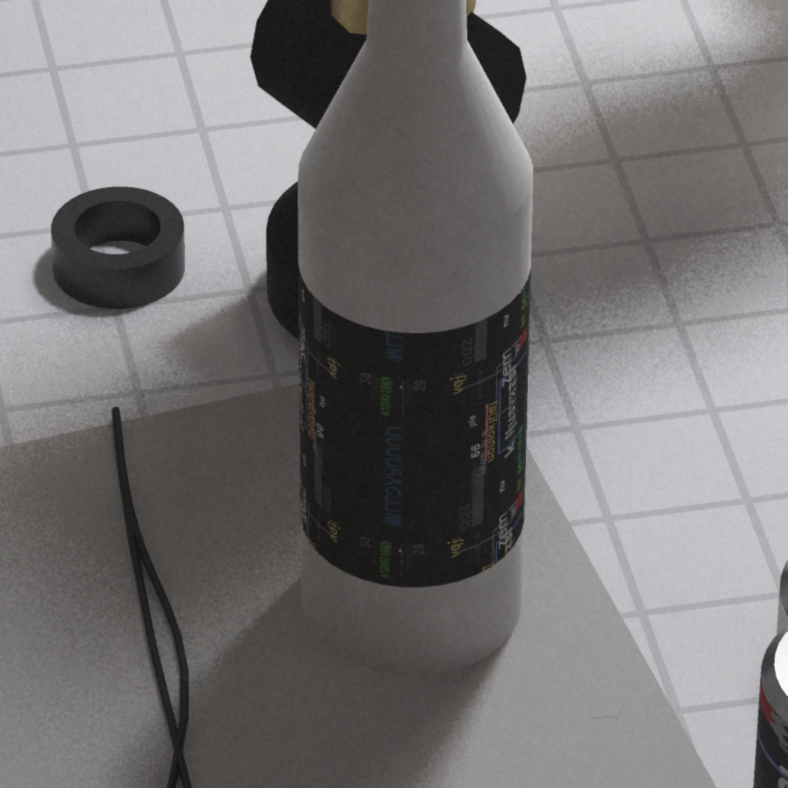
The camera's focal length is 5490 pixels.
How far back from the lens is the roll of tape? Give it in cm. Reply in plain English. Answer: Roughly 201 cm from the viewpoint.
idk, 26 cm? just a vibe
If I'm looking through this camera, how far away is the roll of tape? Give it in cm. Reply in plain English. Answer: 201 cm or so.
